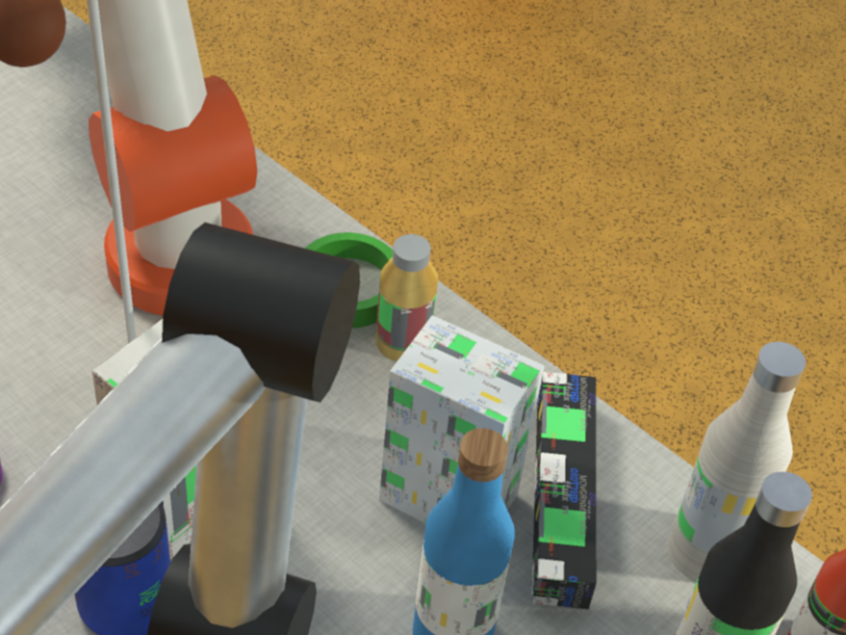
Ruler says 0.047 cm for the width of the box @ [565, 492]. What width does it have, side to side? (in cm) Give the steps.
0.047 cm can't be right, so I'll go by the picture.
Depth ≈ 117.0 cm
Endpoints: (535, 489), (596, 491)
Span in pixels = sqrt((596 - 535)^2 + (491 - 489)^2) = 61 px
Focal length ≈ 1520 px
Real span = depth * span in pixels / focal length = 117.0 * 61 / 1520 = 4.7 cm
